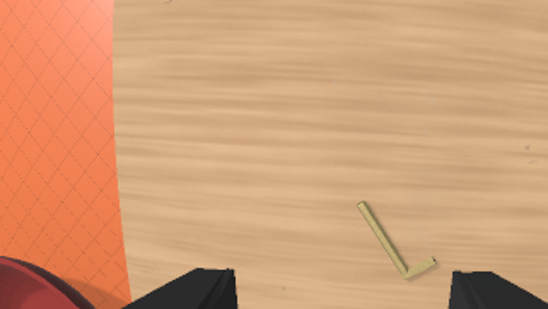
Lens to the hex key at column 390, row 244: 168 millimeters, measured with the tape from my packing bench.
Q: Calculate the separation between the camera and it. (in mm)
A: 168
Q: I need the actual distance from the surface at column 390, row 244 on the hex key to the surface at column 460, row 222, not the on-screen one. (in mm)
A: 28
